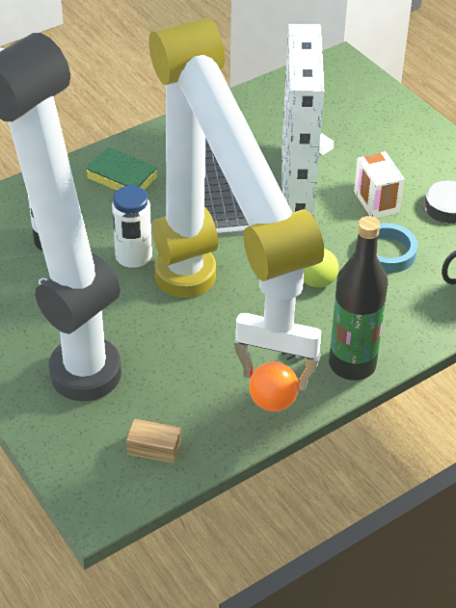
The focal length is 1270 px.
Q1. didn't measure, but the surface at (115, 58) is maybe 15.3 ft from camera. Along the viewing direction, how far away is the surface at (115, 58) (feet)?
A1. 12.9

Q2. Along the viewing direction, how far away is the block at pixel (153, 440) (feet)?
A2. 6.1

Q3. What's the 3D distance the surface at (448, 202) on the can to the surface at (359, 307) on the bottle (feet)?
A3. 1.5

